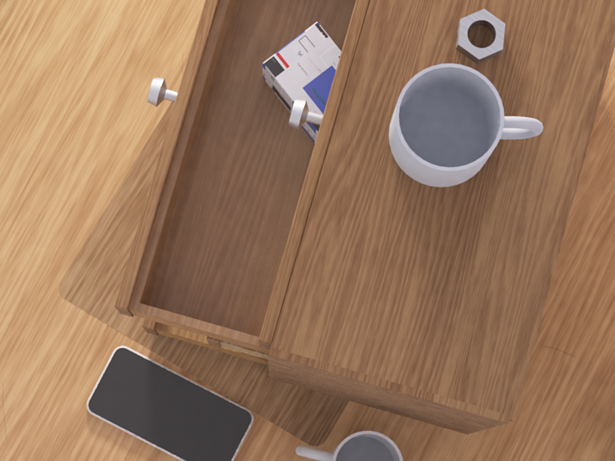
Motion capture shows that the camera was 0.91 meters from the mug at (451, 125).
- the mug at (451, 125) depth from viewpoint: 0.91 meters.
